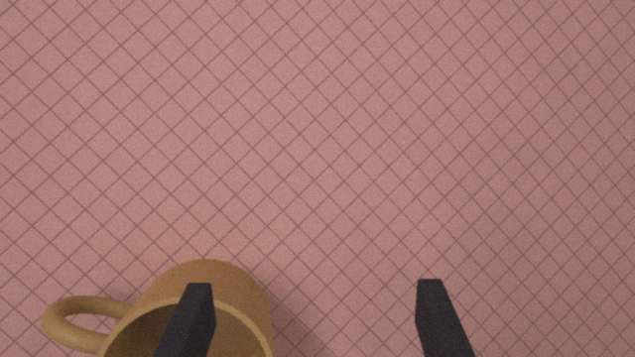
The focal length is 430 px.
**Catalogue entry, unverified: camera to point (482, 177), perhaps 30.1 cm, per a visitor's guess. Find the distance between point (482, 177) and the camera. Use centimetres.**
I'd estimate 29.8 cm.

